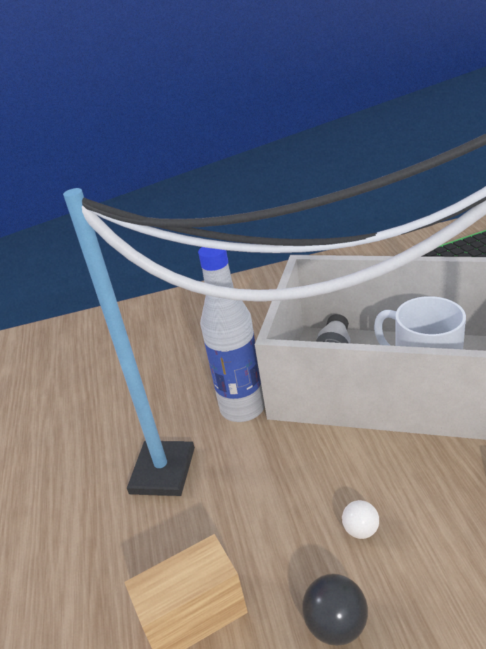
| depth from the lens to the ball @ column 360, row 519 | 23.6 in. |
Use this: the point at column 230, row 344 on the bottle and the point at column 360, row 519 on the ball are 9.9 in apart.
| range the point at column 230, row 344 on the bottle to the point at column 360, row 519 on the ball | 9.9 in. |
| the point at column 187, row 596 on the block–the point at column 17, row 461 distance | 14.7 in. |
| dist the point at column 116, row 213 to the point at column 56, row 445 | 16.3 in. |
